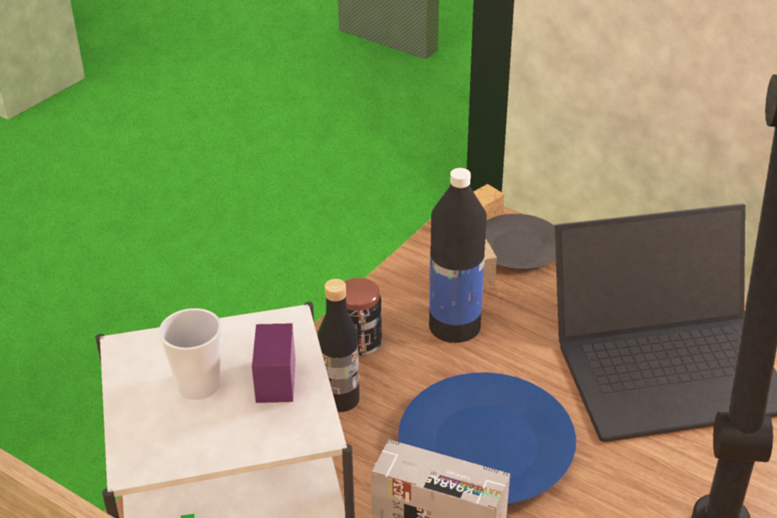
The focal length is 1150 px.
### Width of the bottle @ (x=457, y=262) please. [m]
about 0.09 meters

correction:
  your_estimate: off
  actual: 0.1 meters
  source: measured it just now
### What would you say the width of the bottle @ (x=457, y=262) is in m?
0.1 meters

